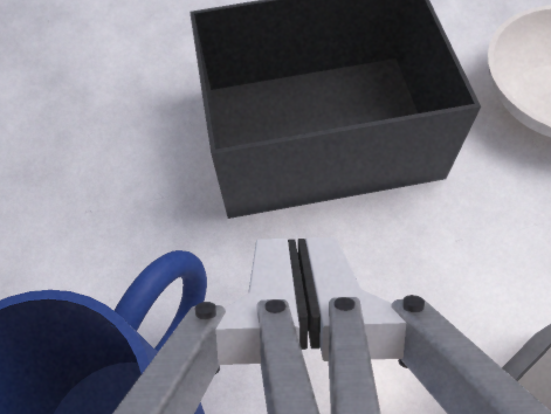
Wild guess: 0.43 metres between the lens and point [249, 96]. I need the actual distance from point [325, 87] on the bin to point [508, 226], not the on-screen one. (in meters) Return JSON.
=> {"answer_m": 0.128}
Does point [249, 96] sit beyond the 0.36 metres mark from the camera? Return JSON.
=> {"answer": false}
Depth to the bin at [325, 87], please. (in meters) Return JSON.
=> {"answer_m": 0.314}
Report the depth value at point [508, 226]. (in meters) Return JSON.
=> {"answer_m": 0.27}
